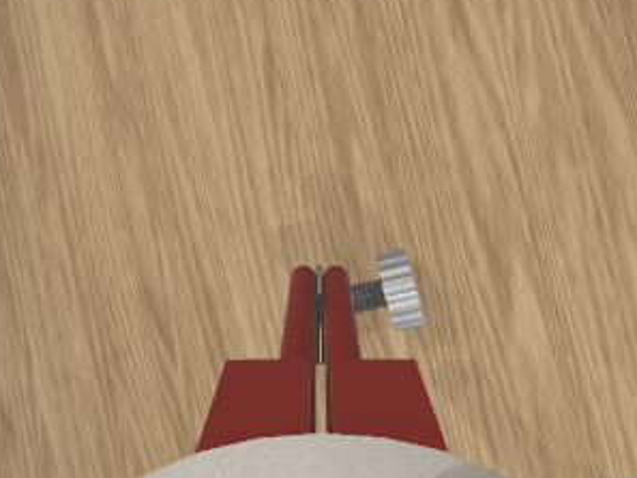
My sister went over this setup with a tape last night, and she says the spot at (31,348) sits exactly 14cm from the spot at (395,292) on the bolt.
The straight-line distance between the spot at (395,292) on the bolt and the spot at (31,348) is 14cm.
